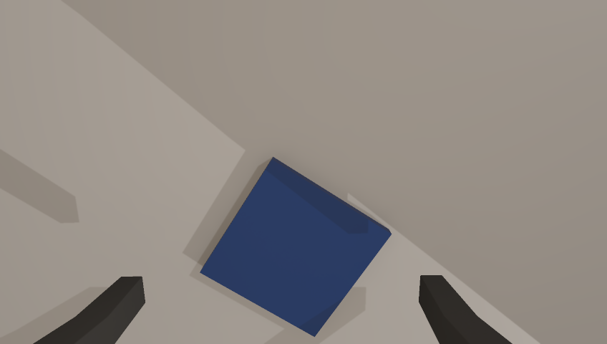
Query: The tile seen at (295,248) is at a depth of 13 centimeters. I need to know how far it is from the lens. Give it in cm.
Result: 13 centimeters, as you mentioned.
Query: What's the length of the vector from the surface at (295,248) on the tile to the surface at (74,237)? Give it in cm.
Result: 7.9 centimeters
